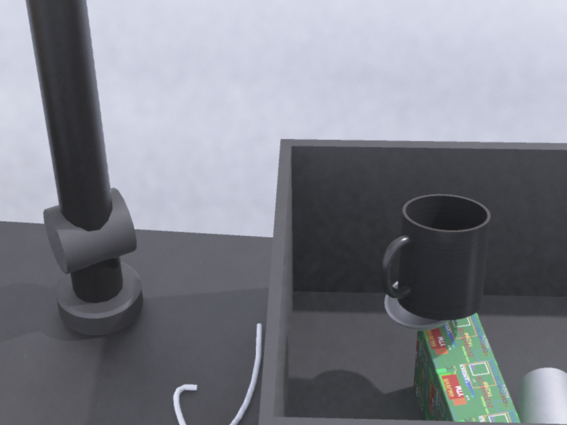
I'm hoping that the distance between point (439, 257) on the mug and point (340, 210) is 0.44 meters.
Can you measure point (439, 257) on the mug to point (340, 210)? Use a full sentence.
The segment joining point (439, 257) on the mug and point (340, 210) has a length of 0.22 meters.
